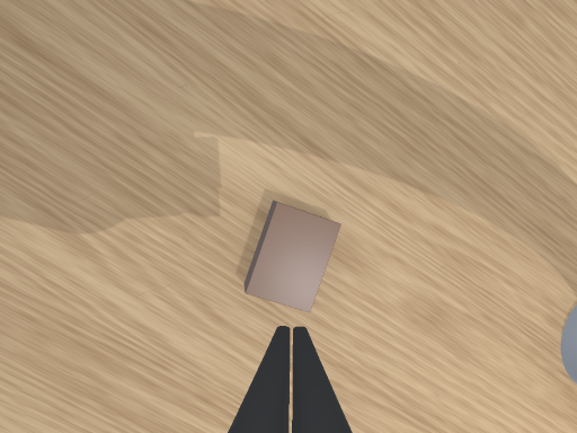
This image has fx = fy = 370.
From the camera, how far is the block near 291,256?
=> 22.4cm.
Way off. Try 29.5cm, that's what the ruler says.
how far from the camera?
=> 29.5cm.
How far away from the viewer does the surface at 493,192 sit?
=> 35.1cm.
